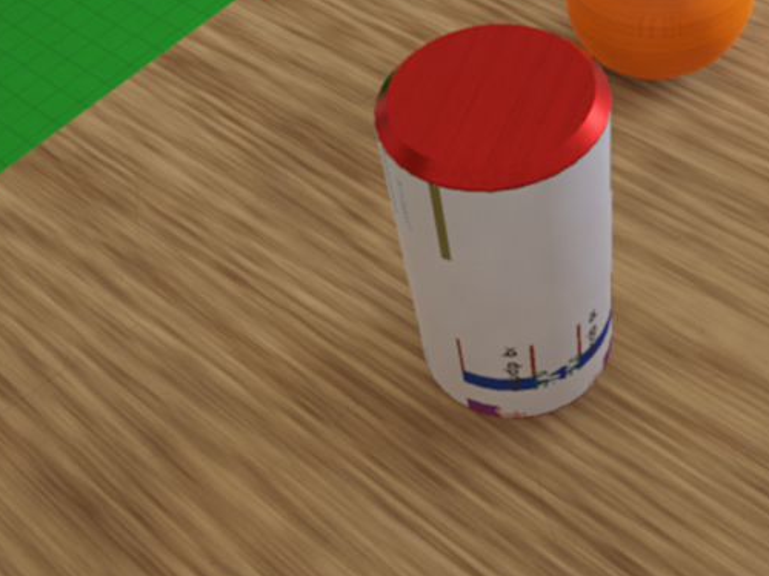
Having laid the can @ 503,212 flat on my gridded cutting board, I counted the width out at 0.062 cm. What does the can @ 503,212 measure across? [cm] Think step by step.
0.062 cm can't be right, so I'll go by the picture.
Distance ≈ 33.1 cm
Edges: (396, 220), (609, 220)
Apparent span = 609 - 396 = 213 px
Focal length ≈ 1140 px
Actual span = distance × apparent span / focal length = 33.1 × 213 / 1140 = 6.2 cm
